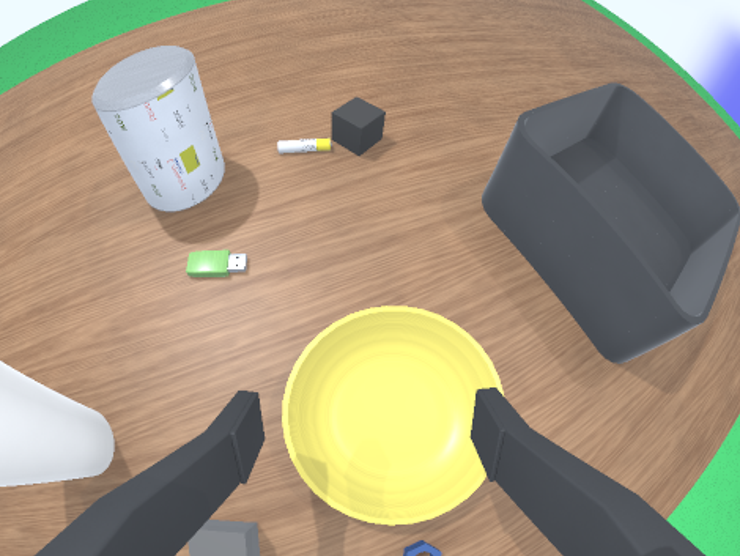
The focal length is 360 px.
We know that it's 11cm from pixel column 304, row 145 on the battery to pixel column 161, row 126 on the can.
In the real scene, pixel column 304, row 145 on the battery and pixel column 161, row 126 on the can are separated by 11cm, point to point.
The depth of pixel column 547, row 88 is 33.8cm.
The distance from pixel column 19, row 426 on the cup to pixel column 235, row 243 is 16.2cm.
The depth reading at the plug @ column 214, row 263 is 20.1cm.
